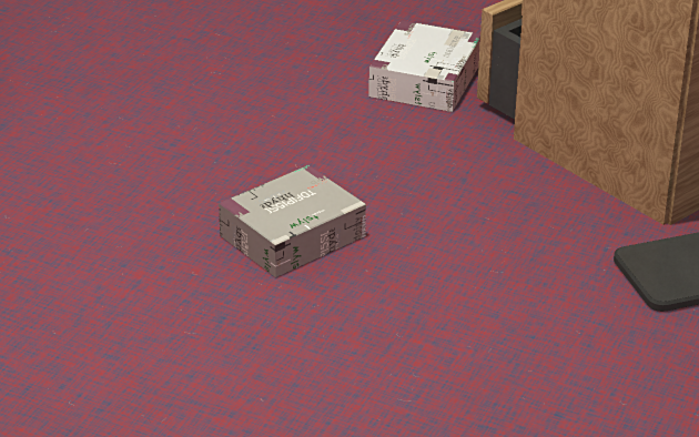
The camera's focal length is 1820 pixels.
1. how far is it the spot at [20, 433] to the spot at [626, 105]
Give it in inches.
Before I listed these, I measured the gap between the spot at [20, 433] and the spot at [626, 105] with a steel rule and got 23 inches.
23 inches
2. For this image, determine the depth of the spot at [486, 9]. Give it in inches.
~66.1 inches
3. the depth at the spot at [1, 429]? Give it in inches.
~53 inches
